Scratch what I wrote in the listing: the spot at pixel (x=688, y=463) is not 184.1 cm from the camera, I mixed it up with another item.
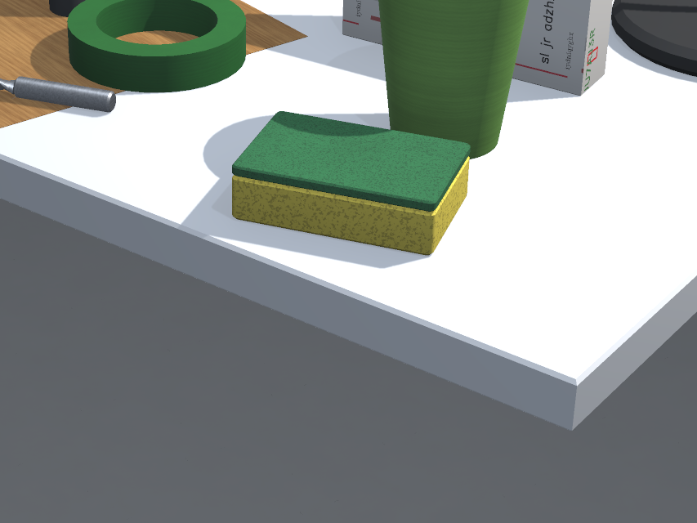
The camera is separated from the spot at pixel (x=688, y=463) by 209.7 cm.
